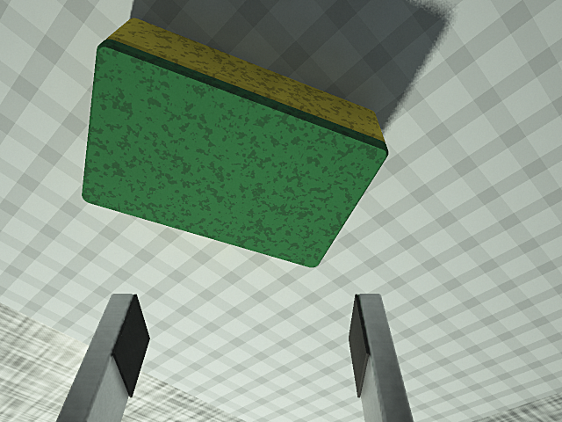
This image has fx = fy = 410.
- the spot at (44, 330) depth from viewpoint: 284 millimeters
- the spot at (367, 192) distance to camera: 205 millimeters
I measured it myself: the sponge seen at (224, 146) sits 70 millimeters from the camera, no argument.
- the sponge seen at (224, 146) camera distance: 70 millimeters
